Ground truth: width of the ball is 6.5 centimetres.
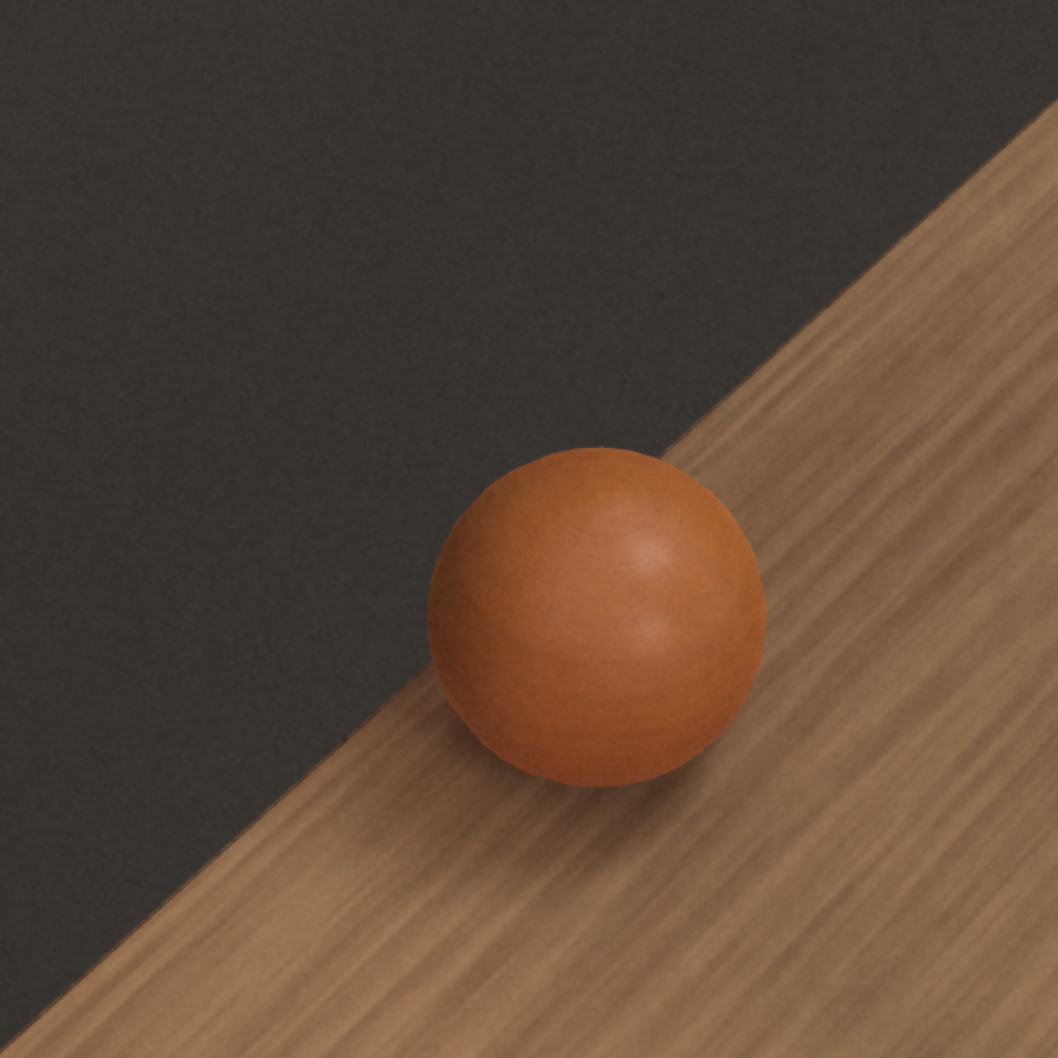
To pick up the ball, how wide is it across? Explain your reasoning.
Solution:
Actual span ≈ 6.5 cm (as stated)
So the width is 6.5 cm.
